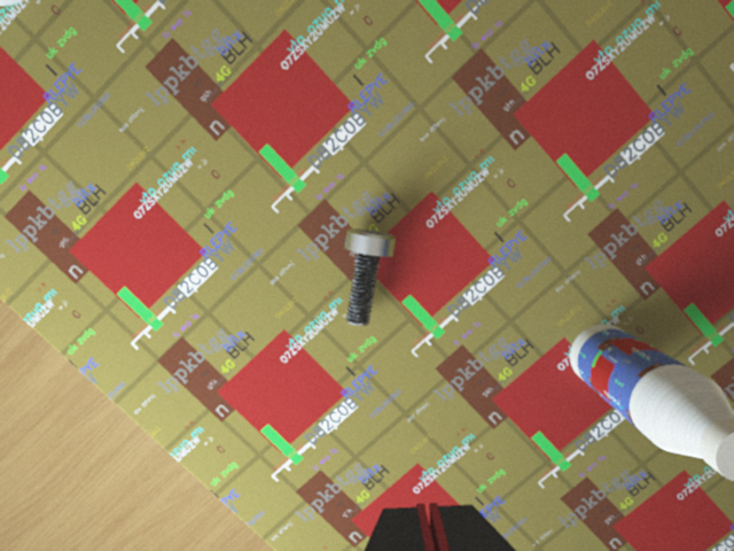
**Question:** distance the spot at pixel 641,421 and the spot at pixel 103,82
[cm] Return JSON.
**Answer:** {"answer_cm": 45.1}

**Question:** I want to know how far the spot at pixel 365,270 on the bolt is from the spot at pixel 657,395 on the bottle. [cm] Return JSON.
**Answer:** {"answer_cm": 21}

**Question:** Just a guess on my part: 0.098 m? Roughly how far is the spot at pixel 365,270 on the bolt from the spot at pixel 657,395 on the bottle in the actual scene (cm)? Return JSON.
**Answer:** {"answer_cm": 21}

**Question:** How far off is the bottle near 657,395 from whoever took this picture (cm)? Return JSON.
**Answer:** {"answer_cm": 31.5}

